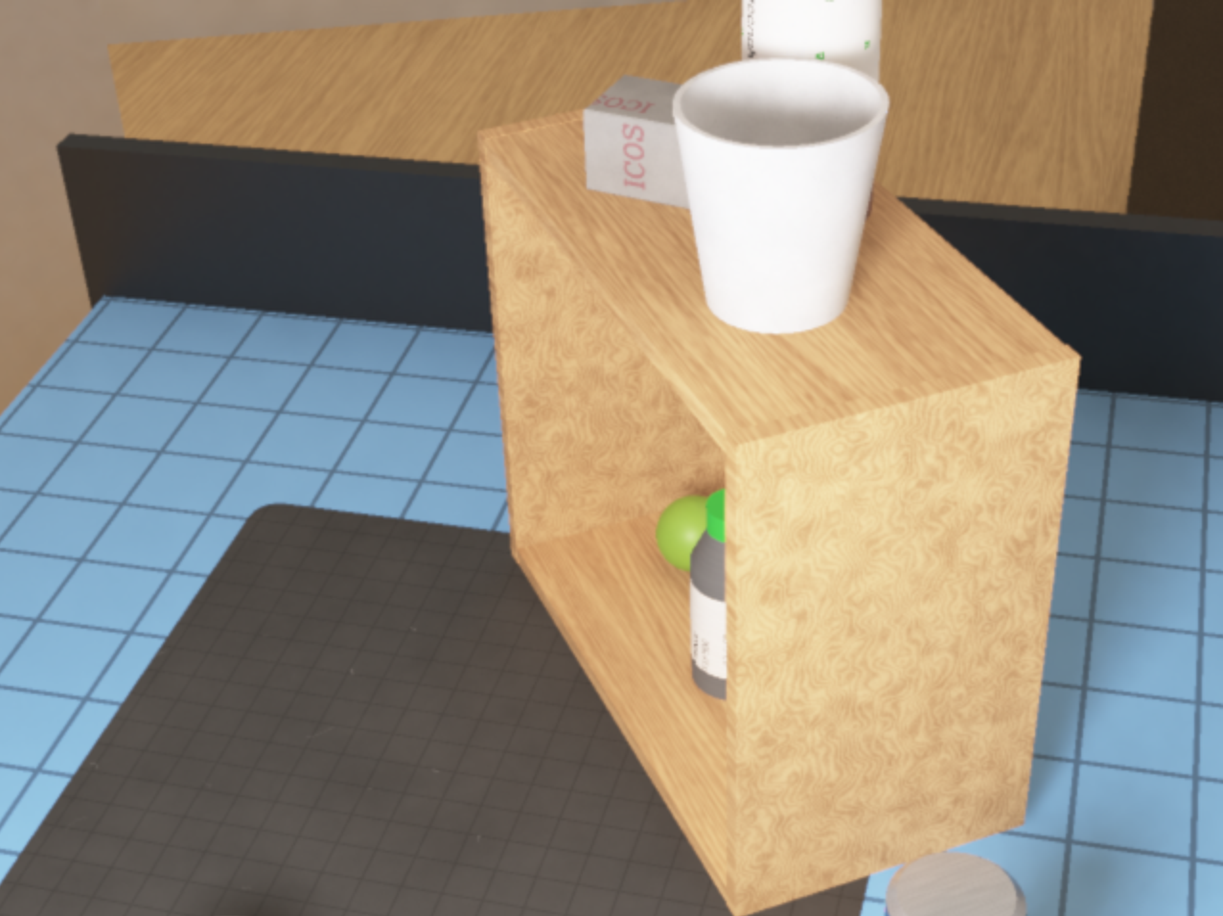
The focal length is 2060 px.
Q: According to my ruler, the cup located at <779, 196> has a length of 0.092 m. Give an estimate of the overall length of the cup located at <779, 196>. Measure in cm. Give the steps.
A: Real size = 9.2 cm (as stated)
No estimate is needed, so the answer is 9.2 cm.
